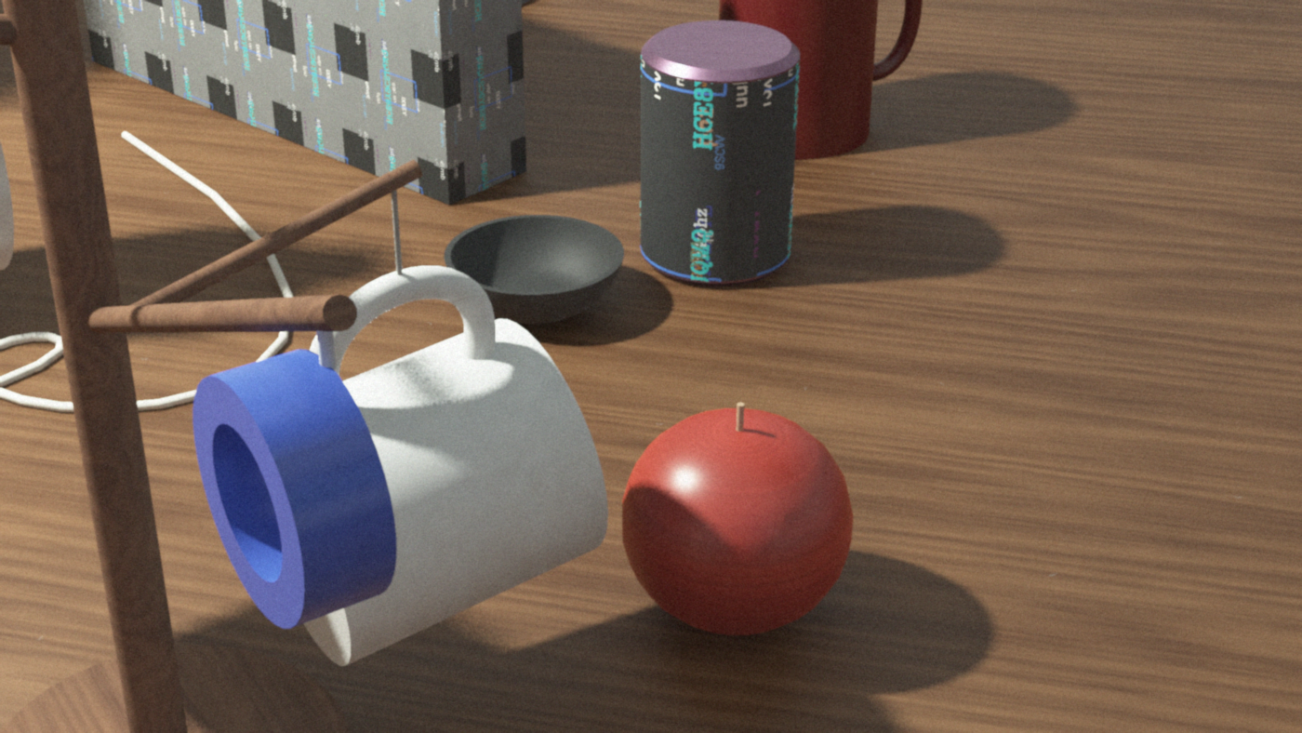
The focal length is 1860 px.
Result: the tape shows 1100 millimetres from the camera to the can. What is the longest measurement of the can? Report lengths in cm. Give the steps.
Depth = 110.0 cm (from the question)
Edges: (720, 20), (720, 286)
Apparent size = 286 - 20 = 266 px
Real size = depth * apparent size / focal length = 110.0 * 266 / 1860 = 15.7 cm
